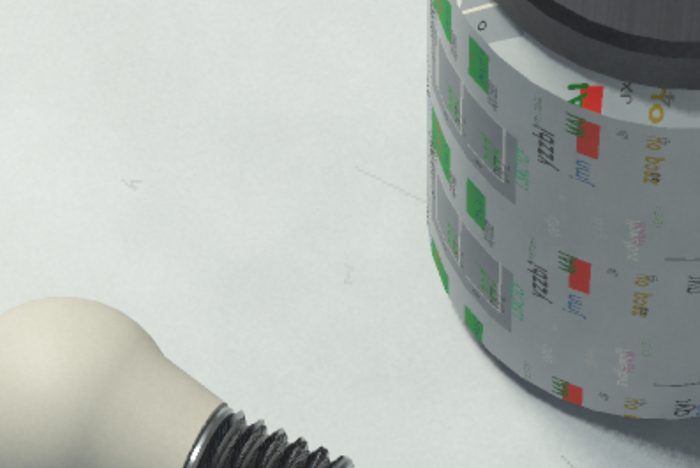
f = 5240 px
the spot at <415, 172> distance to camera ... 100.1cm.
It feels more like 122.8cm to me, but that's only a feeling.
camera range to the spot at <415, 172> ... 100.1cm.
